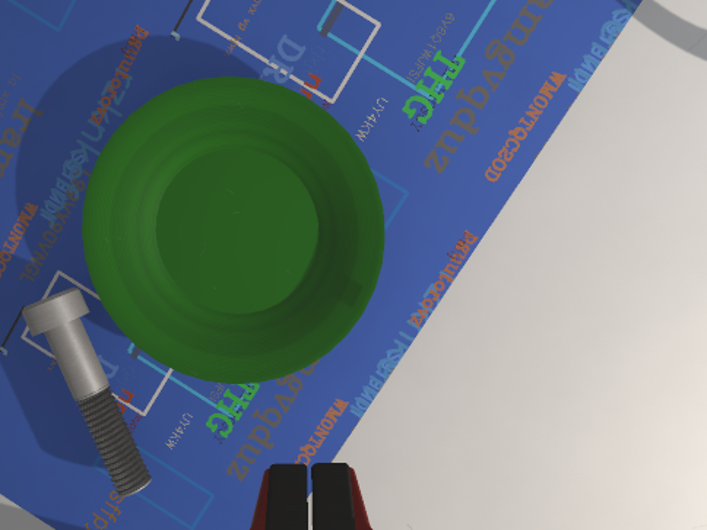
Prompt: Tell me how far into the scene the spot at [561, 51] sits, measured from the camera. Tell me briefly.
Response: 329 mm from the camera.

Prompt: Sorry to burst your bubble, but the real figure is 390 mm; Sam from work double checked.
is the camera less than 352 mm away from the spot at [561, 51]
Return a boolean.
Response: false

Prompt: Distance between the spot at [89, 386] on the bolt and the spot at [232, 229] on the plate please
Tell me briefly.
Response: 132 mm

